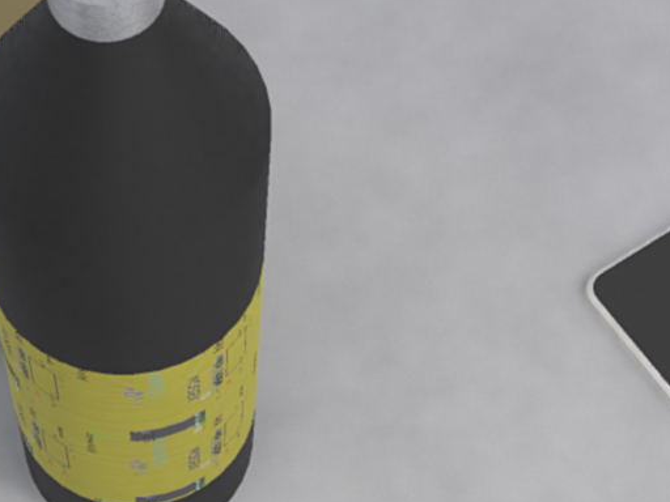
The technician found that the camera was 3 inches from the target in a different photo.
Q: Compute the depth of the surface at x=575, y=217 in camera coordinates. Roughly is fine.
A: 32 inches.
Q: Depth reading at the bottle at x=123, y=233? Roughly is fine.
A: 21 inches.
